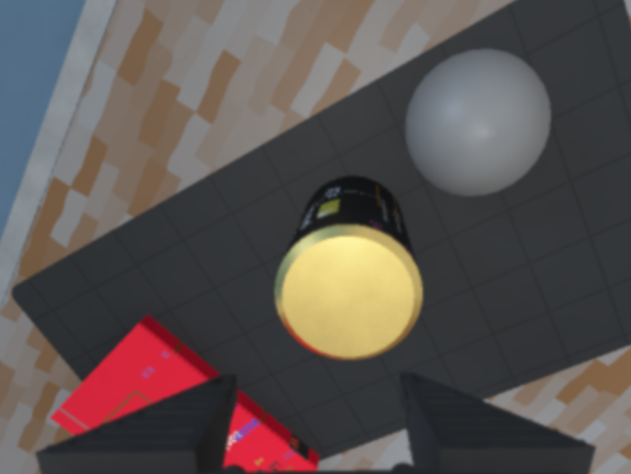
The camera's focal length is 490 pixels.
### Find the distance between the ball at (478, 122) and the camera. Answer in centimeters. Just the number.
23.6

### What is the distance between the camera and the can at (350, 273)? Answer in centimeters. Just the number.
21.1

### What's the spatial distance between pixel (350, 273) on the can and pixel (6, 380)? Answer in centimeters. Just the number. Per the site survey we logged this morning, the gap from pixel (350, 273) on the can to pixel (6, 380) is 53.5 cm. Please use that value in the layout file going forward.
53.5

